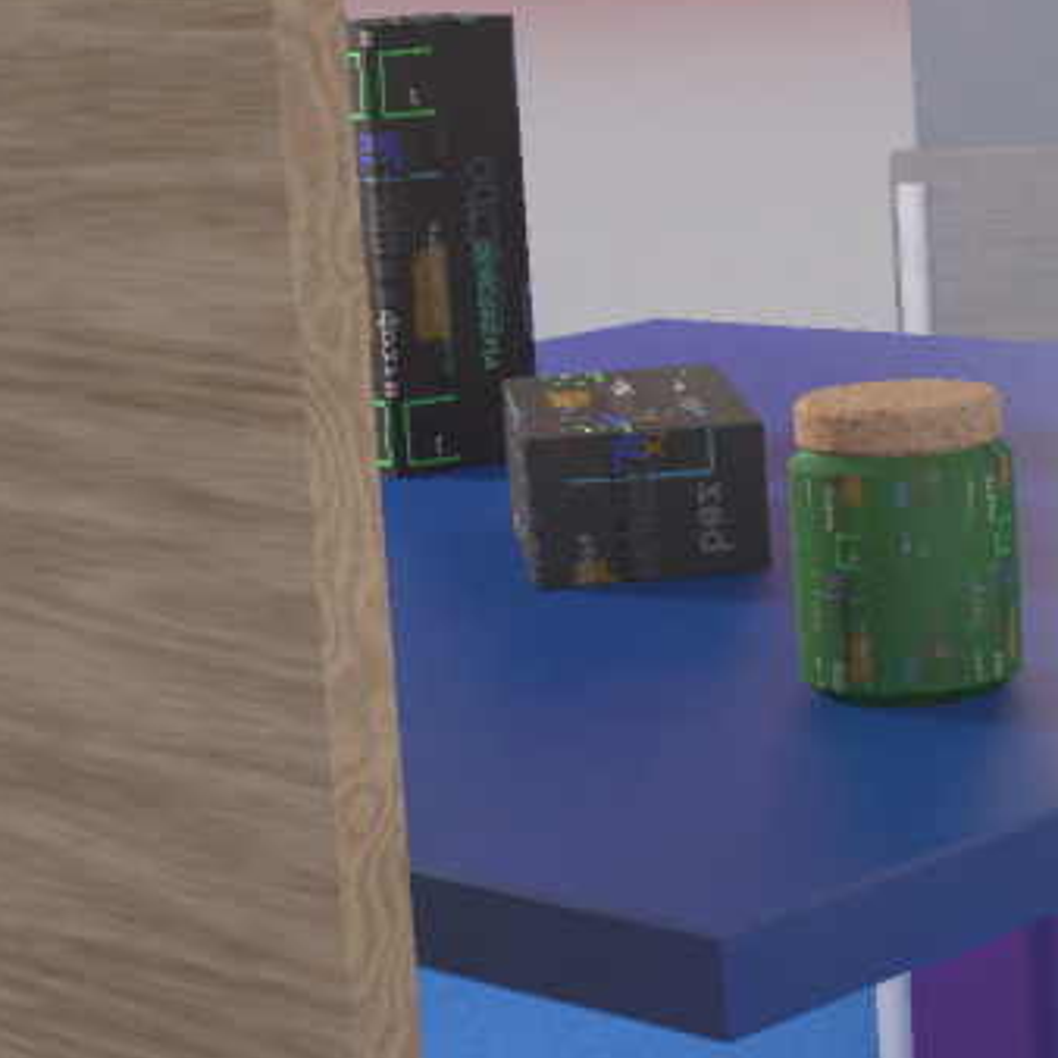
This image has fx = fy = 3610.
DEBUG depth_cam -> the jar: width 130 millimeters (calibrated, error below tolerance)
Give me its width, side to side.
130 millimeters

